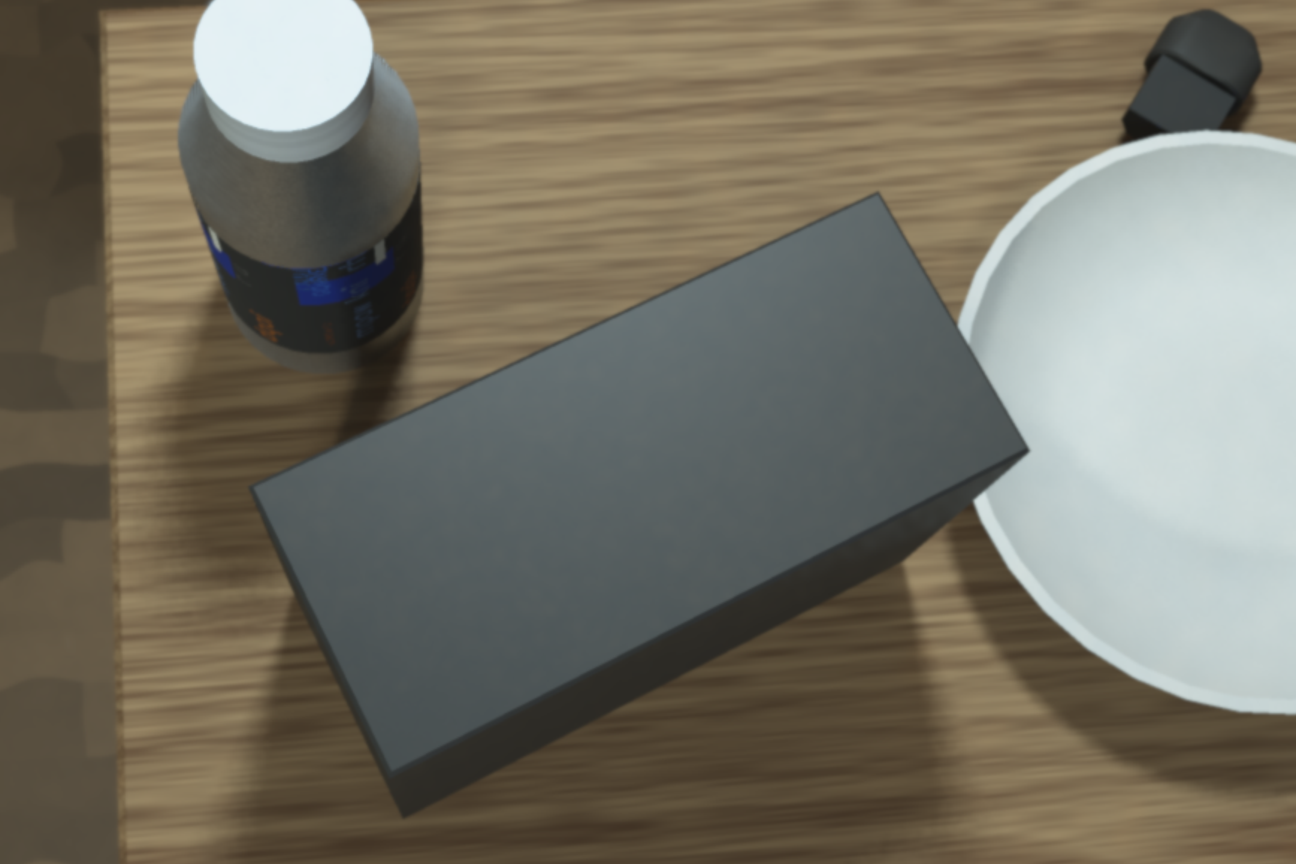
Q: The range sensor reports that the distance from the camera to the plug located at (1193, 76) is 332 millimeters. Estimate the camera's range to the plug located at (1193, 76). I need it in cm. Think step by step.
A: Distance from the camera = 33.2 cm (your figure)
So the depth is 33.2 cm.
